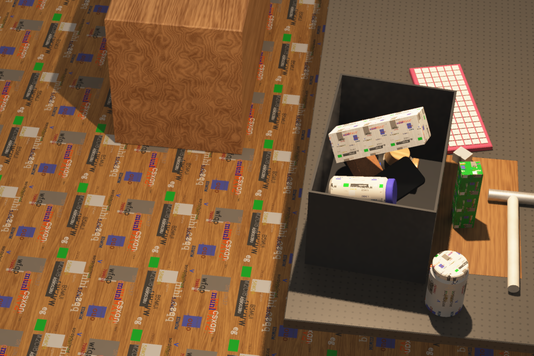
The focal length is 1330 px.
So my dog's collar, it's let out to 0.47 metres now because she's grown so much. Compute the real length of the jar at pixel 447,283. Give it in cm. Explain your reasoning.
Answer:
Distance from the camera ≈ 272.0 cm
Endpoints: (442, 316), (452, 251)
Apparent span = √((452 - 442)² + (316 - 251)²) = 66 px
Actual span = distance from the camera · apparent span / focal length = 272.0 · 66 / 1330 = 13.5 cm
